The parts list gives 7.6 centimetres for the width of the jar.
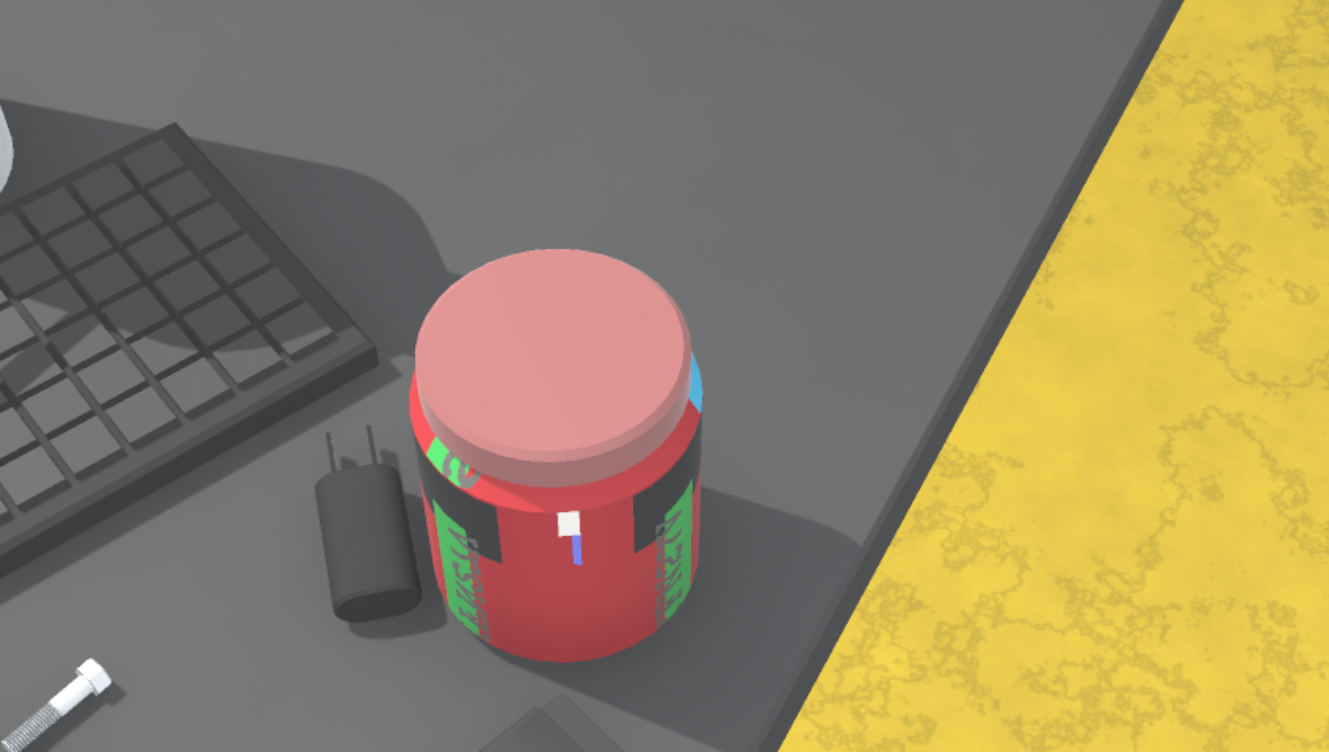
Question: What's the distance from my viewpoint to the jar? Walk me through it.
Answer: Real size = 7.6 cm (as stated)
Edges: (417, 455), (699, 455)
Size in the image = 699 − 417 = 282 px
Focal length ≈ 2050 px
Depth = focal length × real size ÷ size in the image = 2050 × 7.6 ÷ 282 = 55.2 cm
